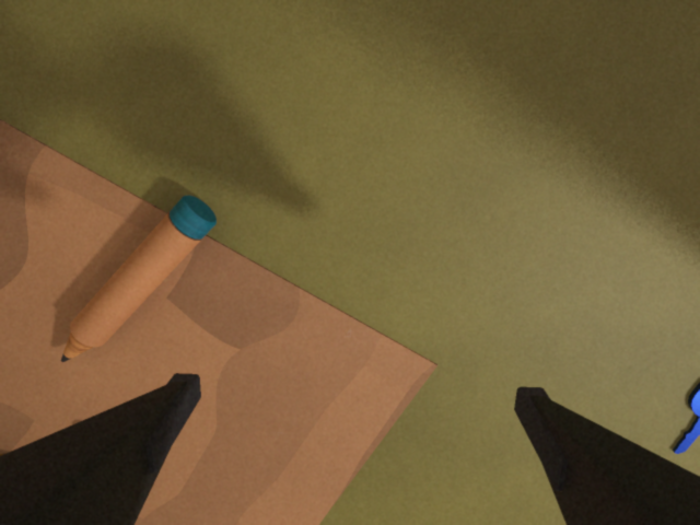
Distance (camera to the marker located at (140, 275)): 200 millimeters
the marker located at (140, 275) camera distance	200 millimeters
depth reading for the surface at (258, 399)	236 millimeters
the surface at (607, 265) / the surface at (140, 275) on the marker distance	204 millimeters
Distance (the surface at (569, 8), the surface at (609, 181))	70 millimeters
